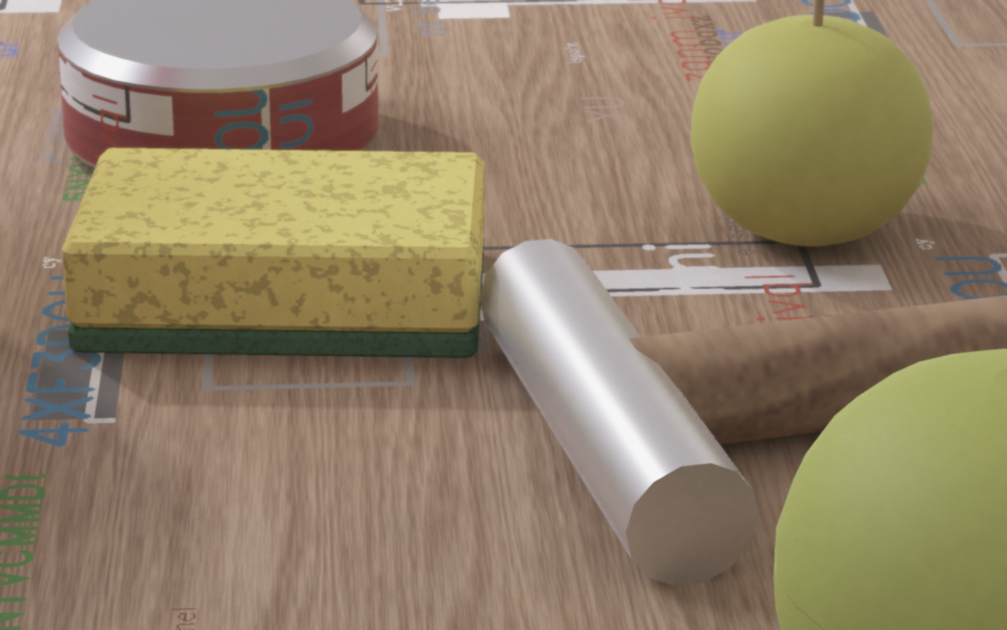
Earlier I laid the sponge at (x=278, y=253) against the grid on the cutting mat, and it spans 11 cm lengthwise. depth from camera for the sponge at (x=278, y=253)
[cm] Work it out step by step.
True span = 11.0 cm (given)
Edges: (62, 249), (483, 255)
Span in the image = √((483 - 62)² + (255 - 249)²) = 421 px
Focal length ≈ 2700 px
Depth = focal length × true span / span in the image = 2700 × 11.0 / 421 = 70.5 cm
